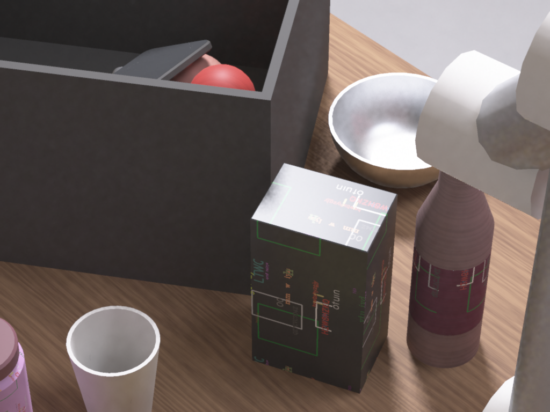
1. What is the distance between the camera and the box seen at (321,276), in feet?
4.3 ft
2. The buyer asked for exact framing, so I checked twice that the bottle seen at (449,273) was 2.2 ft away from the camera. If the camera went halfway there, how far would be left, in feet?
1.1 ft
